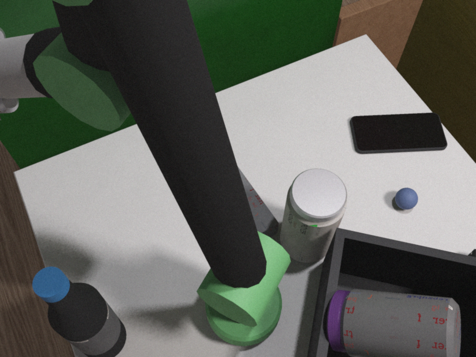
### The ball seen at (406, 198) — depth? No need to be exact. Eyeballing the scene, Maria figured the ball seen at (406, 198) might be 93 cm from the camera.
76 cm

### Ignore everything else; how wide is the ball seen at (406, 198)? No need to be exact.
3 cm

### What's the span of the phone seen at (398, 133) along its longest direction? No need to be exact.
15 cm

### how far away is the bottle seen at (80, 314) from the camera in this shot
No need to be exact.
54 cm

